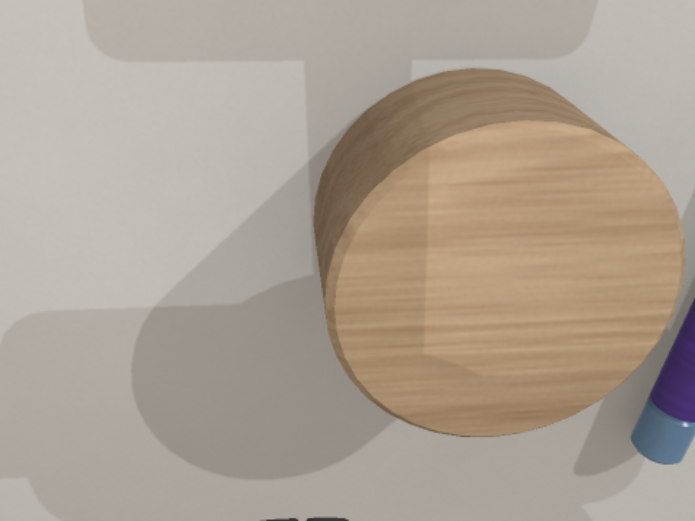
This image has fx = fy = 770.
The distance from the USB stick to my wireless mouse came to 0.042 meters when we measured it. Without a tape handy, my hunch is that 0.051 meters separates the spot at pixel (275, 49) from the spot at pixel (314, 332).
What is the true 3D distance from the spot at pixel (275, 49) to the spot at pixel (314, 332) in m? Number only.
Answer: 0.047
